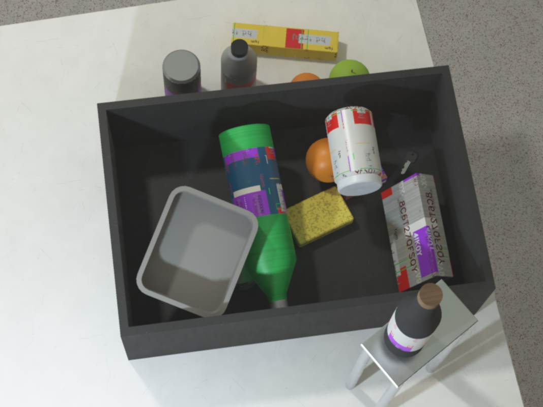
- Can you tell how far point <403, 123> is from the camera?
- 2.18 m
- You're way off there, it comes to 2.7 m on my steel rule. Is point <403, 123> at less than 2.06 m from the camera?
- No
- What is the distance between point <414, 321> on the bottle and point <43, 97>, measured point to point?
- 1.15 m
